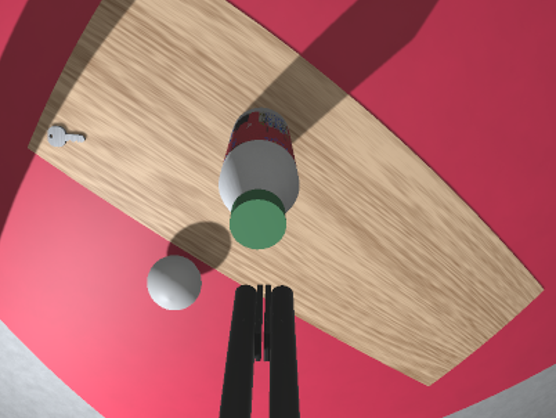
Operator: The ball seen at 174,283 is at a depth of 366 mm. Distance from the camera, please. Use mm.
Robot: 366
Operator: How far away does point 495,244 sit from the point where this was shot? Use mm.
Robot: 419
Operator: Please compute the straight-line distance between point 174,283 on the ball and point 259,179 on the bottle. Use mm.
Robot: 190
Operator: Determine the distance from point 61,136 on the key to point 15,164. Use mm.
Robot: 74
